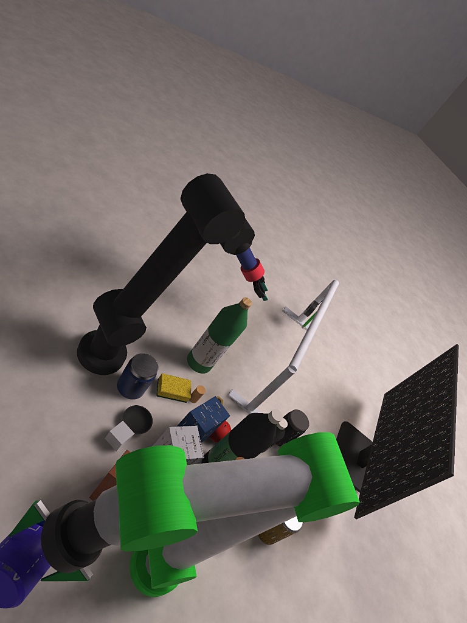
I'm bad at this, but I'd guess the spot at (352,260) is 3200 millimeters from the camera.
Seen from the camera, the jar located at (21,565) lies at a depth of 566 millimeters.
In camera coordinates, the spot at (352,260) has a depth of 2350 millimeters.
